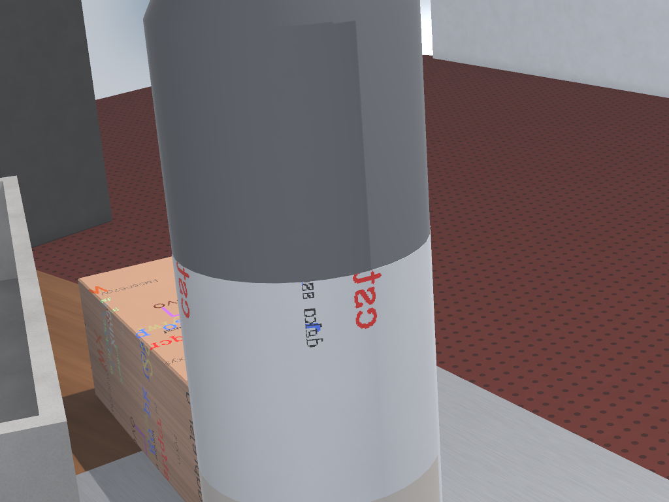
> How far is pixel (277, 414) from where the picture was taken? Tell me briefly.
Pixel (277, 414) sits 367mm from the camera.
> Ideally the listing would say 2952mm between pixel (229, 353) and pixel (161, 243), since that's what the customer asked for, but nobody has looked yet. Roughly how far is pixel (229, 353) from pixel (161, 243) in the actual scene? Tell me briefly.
Measured in 3D, the distance from pixel (229, 353) to pixel (161, 243) is 3065mm.
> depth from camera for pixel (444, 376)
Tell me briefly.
Seen from the camera, pixel (444, 376) lies at a depth of 633mm.
